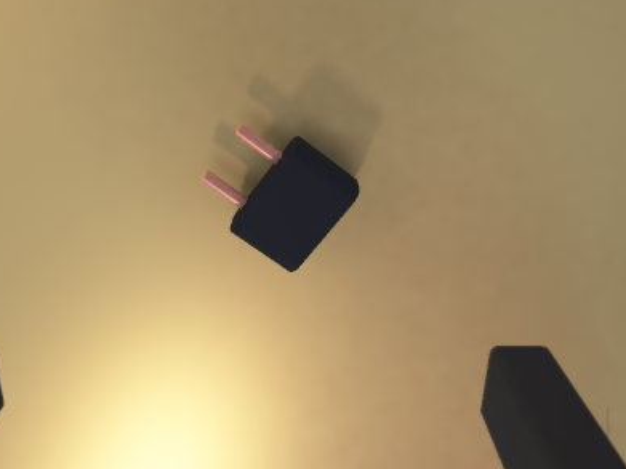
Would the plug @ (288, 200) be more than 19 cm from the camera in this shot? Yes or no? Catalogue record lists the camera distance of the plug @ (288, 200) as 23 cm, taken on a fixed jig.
Yes
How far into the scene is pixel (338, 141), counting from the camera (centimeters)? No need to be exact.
24
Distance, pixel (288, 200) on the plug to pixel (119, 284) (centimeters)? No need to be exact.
10
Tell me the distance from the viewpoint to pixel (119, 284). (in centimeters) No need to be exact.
27
